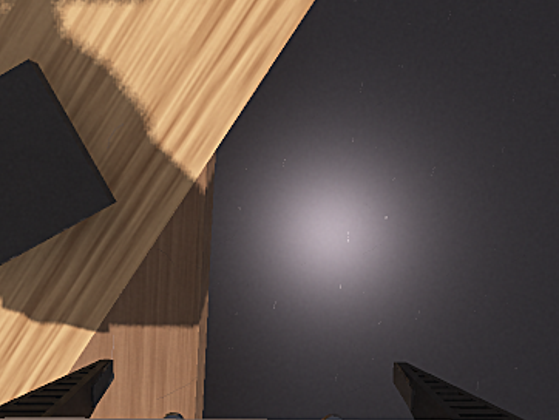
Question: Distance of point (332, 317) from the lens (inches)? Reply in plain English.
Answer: Looks like 44.3 in.

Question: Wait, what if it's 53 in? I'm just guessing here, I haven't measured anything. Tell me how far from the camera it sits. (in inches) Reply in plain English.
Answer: It's about 44.3 in away.

